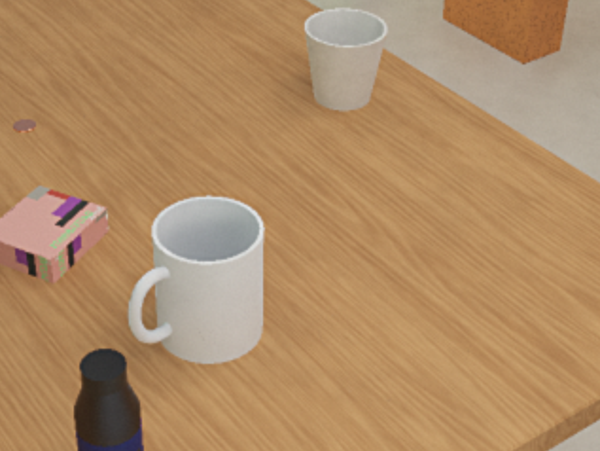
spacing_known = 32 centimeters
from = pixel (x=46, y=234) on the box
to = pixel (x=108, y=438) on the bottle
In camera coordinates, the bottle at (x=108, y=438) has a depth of 79 centimeters.
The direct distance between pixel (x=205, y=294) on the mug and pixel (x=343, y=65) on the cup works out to 41 centimeters.
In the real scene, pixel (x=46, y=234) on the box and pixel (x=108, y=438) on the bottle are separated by 32 centimeters, point to point.
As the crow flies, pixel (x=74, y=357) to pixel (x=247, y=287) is 16 centimeters.
